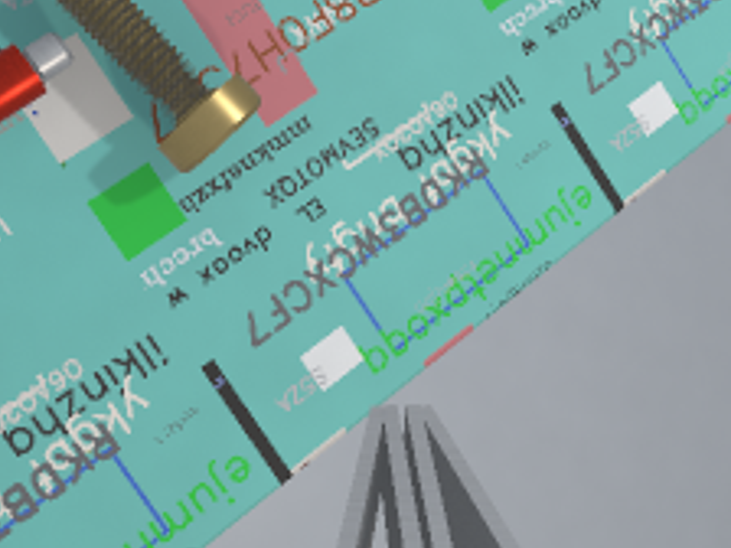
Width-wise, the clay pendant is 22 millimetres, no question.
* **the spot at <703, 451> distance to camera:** 1249 millimetres
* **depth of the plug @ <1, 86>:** 264 millimetres
